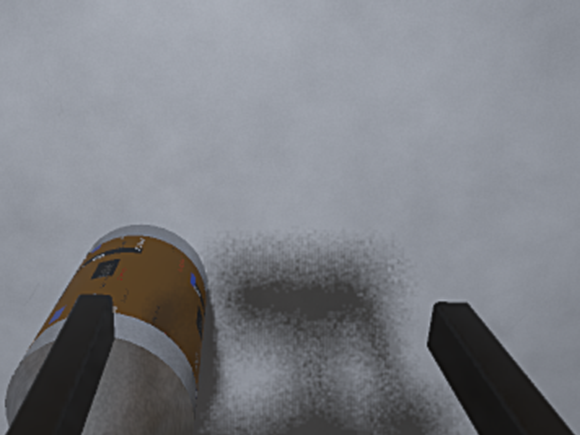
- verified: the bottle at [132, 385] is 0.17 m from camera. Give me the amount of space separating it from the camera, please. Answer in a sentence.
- The depth is 0.17 m.
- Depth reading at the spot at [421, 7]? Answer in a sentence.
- That's 0.252 m.
